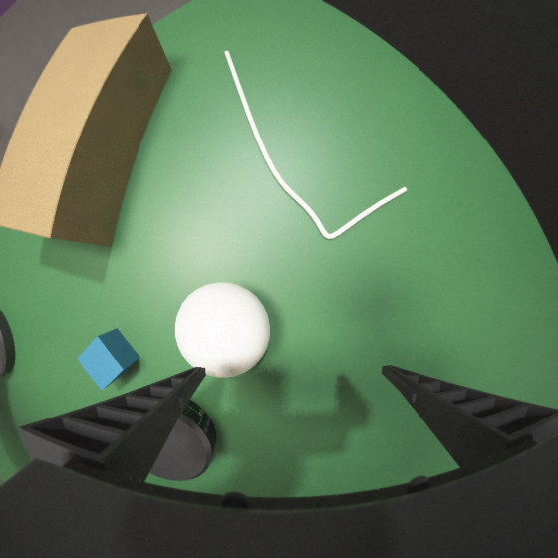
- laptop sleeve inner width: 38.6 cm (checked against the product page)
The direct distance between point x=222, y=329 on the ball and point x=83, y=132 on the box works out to 16.1 cm.
